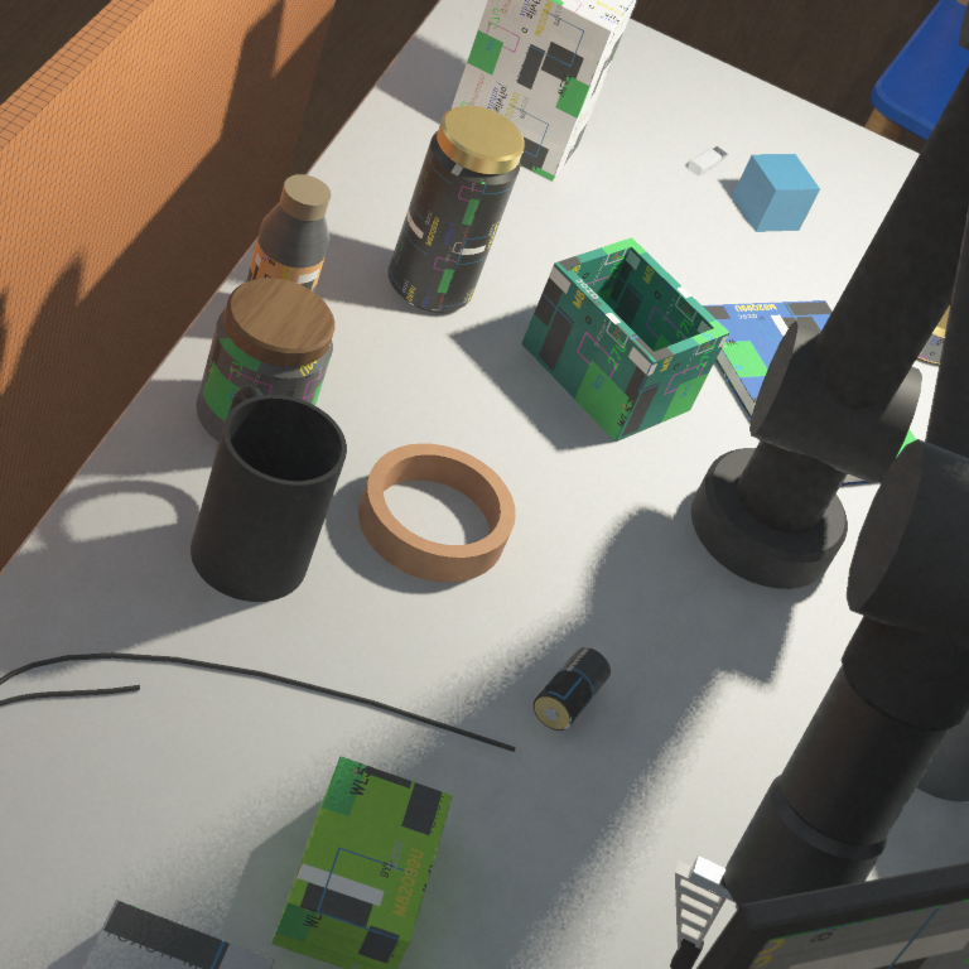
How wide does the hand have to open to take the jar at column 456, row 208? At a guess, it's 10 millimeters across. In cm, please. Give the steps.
Distance ≈ 132.6 cm
Endpoints: (412, 194), (499, 223)
Apparent size = √((499 − 412)² + (223 − 194)²) = 92 px
Focal length ≈ 1960 px
Physical size = distance × apparent size / focal length = 132.6 × 92 / 1960 = 6.2 cm
